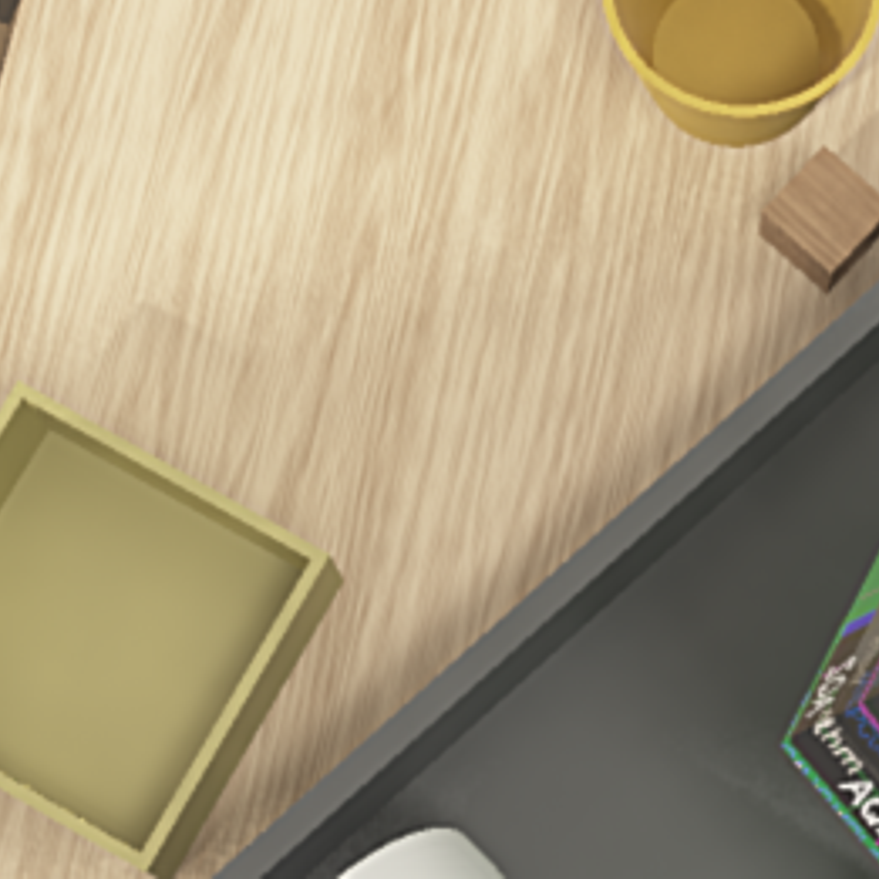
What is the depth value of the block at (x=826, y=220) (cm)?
102.7cm.
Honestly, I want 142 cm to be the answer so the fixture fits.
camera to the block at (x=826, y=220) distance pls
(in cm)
102.7cm.
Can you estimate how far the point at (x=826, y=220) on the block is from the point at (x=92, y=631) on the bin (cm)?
25.5cm.
